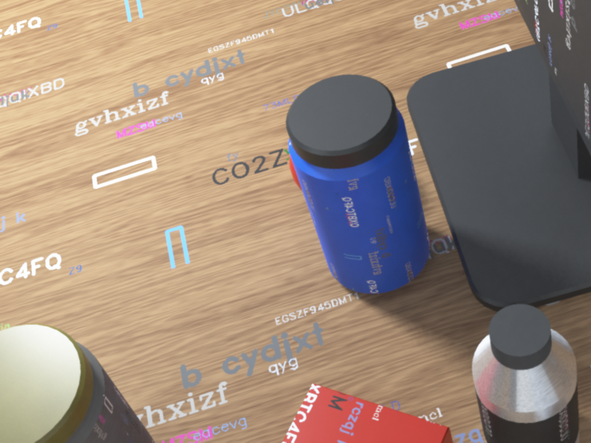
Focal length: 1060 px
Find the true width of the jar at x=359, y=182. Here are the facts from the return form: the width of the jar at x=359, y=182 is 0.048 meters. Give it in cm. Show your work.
Physical span = 4.8 cm (from the question)
No estimate is needed, so the answer is 4.8 cm.
